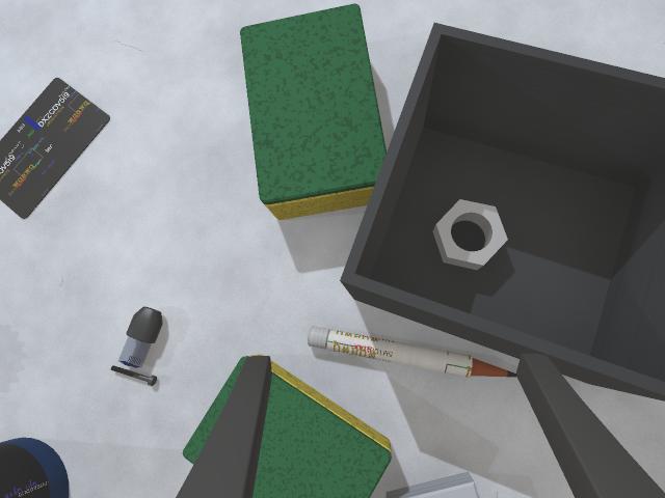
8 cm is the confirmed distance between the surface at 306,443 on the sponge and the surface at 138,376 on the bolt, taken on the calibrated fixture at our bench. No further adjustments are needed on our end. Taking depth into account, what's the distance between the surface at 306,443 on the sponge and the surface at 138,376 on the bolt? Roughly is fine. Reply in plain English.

8 cm

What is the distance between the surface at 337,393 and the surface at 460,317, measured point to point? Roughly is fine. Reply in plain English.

I get 8 cm.

